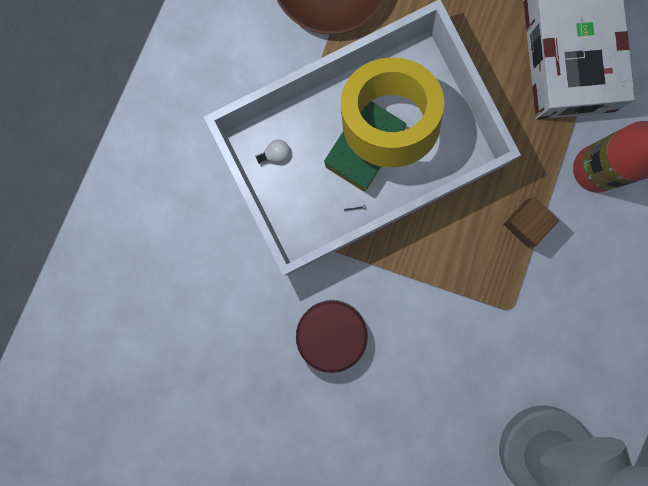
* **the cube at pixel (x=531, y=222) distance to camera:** 812 mm.
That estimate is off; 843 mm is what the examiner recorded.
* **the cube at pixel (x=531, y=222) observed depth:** 843 mm.
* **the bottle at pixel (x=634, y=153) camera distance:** 721 mm.
